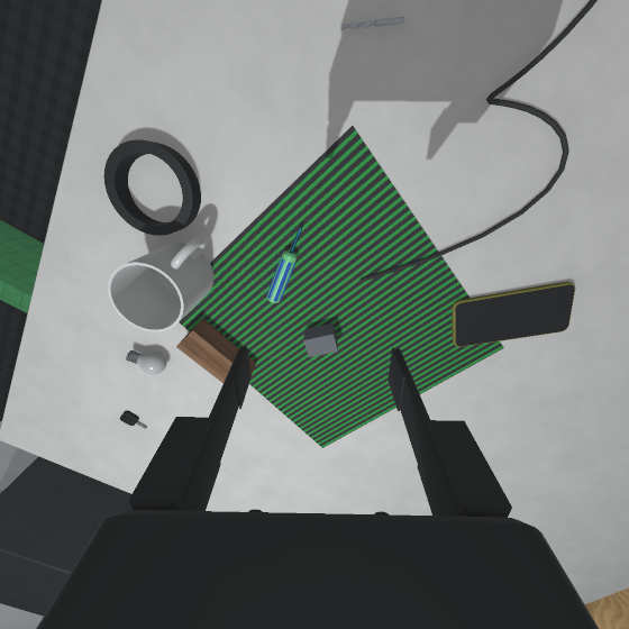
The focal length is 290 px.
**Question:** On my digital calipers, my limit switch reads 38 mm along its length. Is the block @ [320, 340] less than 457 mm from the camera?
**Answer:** Yes

